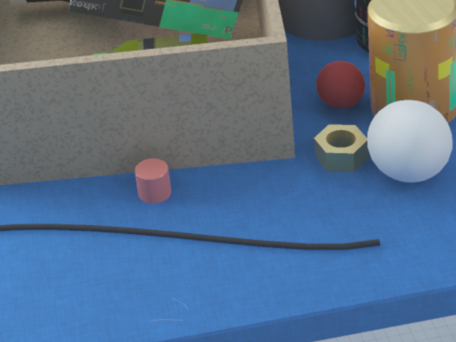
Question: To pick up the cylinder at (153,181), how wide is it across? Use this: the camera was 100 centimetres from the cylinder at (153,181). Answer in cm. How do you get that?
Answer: Depth ≈ 100.0 cm (your figure)
Edge pixels: (137, 183), (169, 178)
Span in the image = √((169 - 137)² + (183 - 178)²) = 32 px
Focal length ≈ 1240 px
Physical span = depth × span in the image / focal length = 100.0 × 32 / 1240 = 2.6 cm
